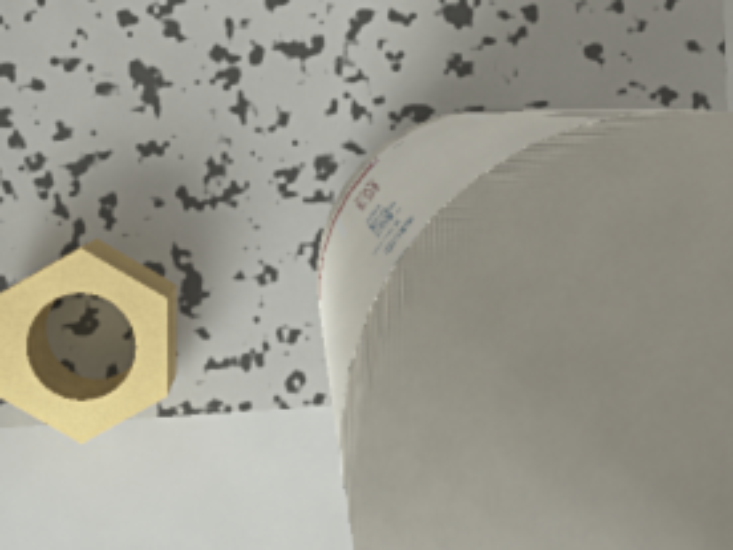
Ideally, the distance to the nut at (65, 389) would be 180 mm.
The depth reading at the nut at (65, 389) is 213 mm.
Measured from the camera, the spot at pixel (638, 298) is 77 mm away.
